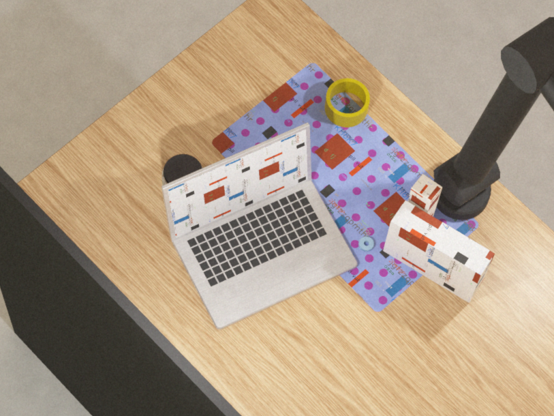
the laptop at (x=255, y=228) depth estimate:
3.31 metres
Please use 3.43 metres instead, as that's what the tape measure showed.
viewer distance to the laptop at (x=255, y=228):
3.43 metres
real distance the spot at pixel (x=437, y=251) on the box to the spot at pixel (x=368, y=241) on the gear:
0.21 metres
